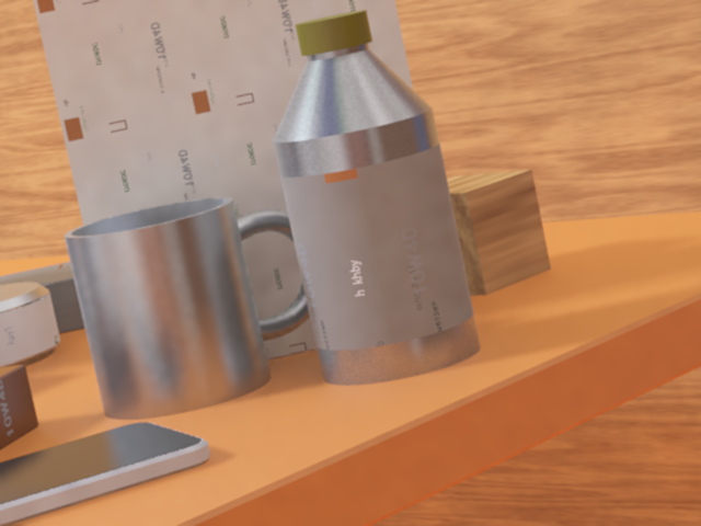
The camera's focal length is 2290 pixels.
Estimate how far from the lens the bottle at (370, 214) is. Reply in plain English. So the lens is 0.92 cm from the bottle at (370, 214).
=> Roughly 0.918 m. The 0.92 cm figure must have the wrong number or unit.
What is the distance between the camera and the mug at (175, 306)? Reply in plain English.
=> Around 0.945 m.
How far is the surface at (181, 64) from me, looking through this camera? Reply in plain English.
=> Roughly 1.008 m.
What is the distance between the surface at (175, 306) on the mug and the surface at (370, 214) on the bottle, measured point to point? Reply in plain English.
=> I'd say 0.093 m.
